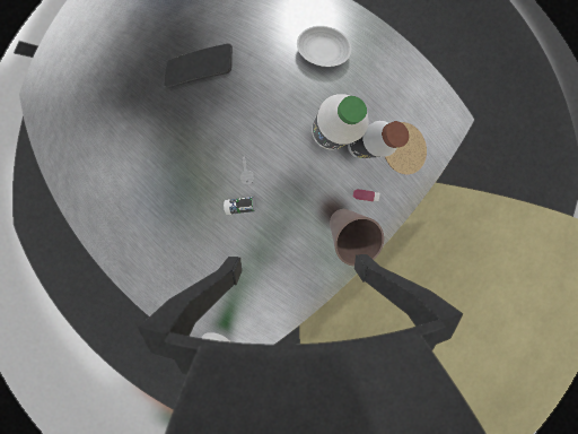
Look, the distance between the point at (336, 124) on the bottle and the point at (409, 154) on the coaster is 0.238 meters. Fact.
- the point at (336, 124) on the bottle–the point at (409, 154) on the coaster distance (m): 0.238
